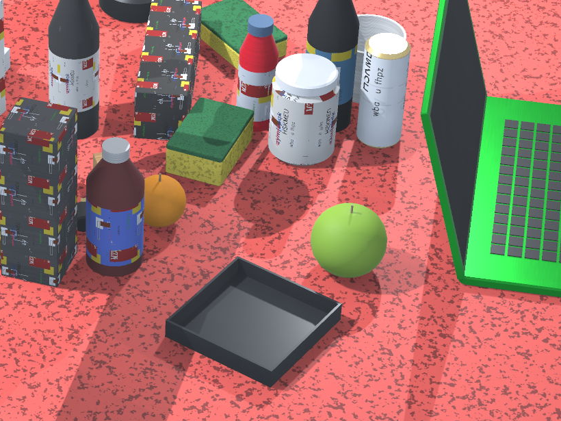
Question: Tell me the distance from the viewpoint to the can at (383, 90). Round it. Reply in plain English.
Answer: Roughly 2.6 metres from the viewpoint.

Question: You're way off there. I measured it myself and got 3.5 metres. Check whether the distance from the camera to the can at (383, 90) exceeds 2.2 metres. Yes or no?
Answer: Yes.

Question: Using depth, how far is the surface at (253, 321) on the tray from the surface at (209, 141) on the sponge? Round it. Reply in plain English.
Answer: Straight line: 0.4 metres.

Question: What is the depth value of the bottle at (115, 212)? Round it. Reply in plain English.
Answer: 3.2 metres.

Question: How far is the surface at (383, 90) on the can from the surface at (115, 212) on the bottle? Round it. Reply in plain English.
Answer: Straight line: 0.5 metres.

